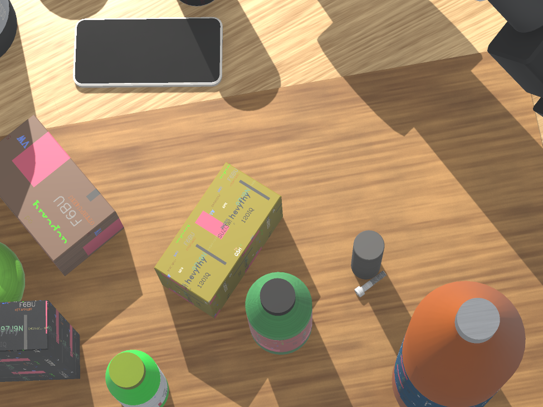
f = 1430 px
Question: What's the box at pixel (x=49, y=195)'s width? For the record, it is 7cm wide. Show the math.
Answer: Actual span ~ 7.0 cm (given)
No estimate is needed, so the answer is 7.0 cm.
